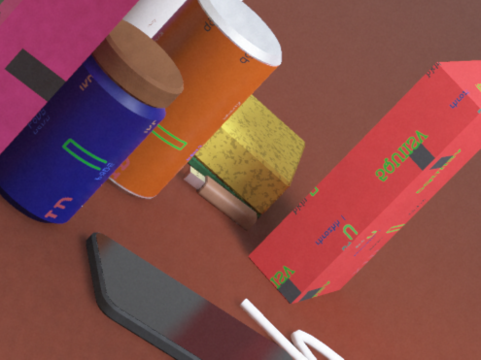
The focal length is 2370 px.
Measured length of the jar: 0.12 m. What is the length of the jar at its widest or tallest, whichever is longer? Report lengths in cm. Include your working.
Physical size ≈ 12.0 cm (given)
There's nothing to calculate: the length is 12.0 cm.
